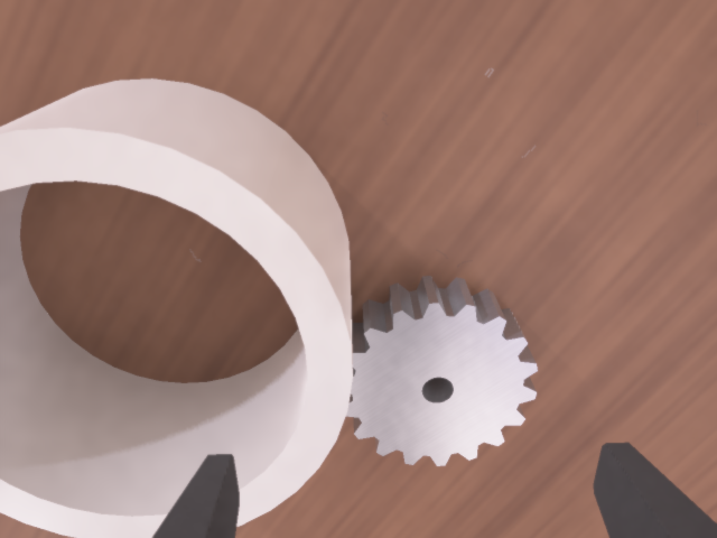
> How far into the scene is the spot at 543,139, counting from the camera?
Depth: 14.9 centimeters.
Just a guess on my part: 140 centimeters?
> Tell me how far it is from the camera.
Looks like 14.9 centimeters.
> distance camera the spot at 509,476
Approximately 19.6 centimeters.
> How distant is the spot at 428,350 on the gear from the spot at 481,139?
approx 5.4 centimeters
